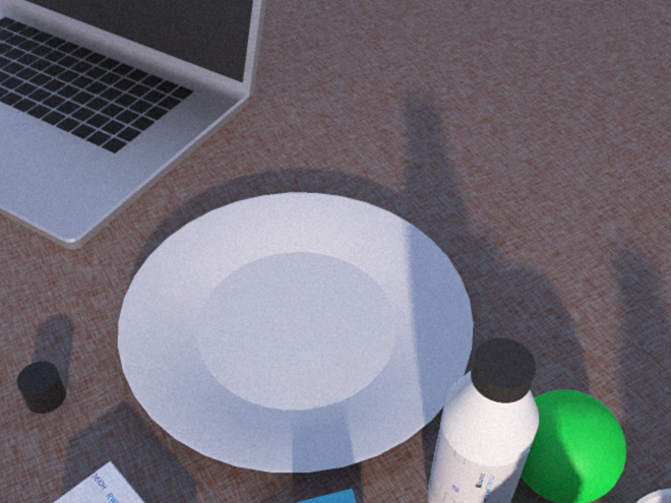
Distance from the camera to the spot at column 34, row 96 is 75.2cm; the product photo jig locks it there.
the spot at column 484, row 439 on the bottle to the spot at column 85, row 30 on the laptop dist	64.5cm
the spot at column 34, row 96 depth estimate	75.2cm
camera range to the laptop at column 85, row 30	83.4cm
